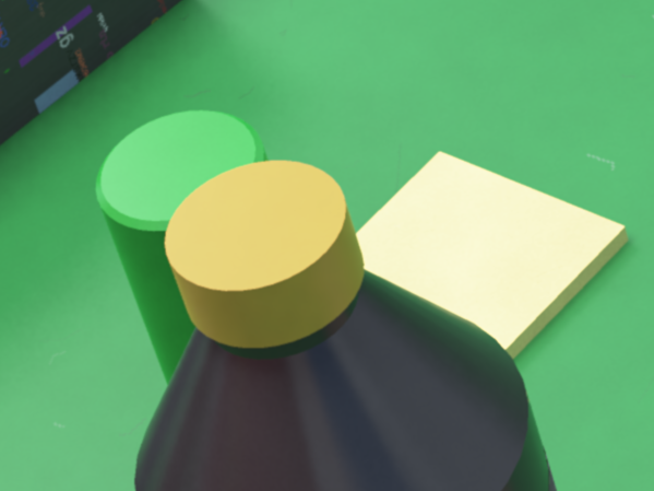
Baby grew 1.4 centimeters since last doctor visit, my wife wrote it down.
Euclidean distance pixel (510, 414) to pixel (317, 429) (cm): 3.7
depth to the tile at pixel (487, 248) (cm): 95.5
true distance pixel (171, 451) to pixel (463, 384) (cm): 5
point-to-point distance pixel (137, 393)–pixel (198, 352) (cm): 21.5
